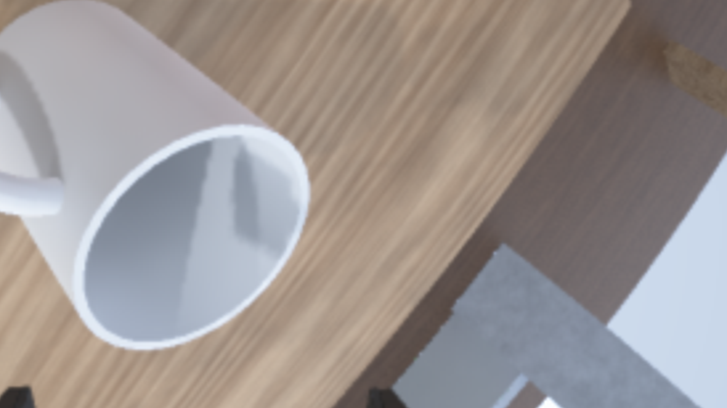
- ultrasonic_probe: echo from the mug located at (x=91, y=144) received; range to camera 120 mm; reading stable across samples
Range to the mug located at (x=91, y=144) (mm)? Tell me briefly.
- Depth: 120 mm.
